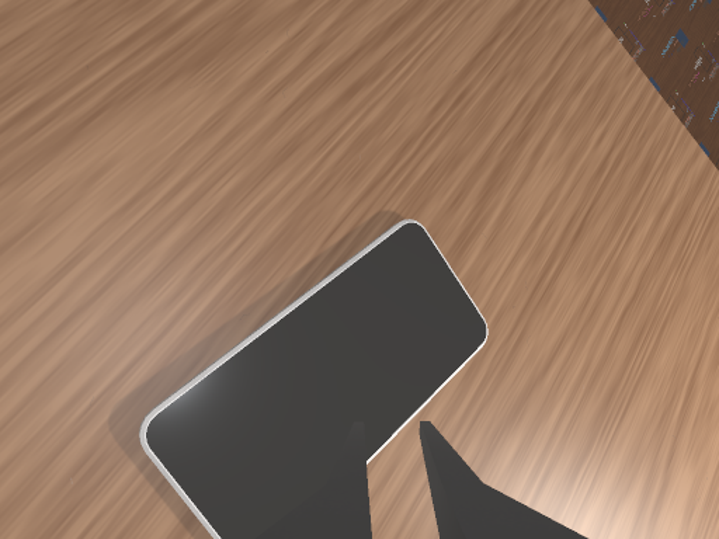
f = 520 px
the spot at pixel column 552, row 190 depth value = 31 centimetres
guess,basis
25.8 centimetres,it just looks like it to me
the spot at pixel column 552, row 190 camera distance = 31 centimetres
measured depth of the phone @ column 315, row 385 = 22 centimetres
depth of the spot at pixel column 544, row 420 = 28 centimetres
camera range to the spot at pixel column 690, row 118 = 145.6 centimetres
